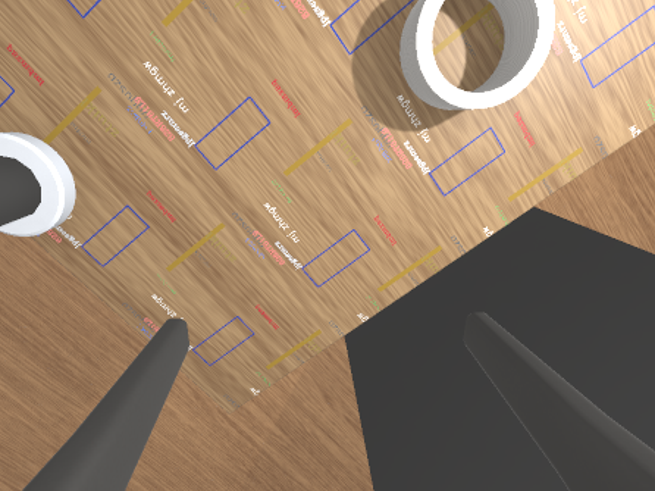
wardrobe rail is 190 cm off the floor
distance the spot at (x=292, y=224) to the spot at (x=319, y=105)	10.9 cm.
